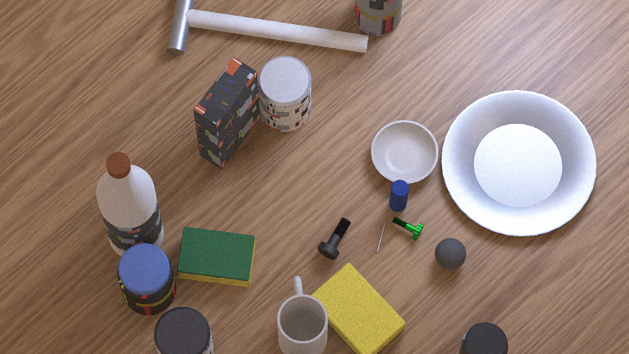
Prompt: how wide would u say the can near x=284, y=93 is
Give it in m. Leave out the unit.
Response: 0.07

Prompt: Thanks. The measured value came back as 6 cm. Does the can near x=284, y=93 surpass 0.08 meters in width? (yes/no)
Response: no

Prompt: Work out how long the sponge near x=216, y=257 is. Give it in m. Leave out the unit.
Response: 0.08

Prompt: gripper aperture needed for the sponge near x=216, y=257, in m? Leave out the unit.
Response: 0.06

